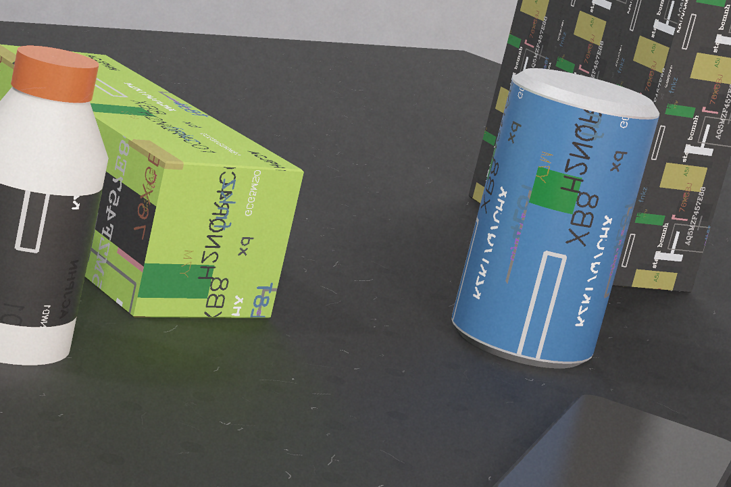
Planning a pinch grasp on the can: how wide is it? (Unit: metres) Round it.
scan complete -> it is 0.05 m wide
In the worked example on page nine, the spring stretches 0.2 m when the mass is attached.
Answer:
It's 0.05 m, as stated.
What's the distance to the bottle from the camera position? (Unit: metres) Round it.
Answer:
That's 0.49 m.
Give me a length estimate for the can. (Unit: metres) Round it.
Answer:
It's 0.1 m long.
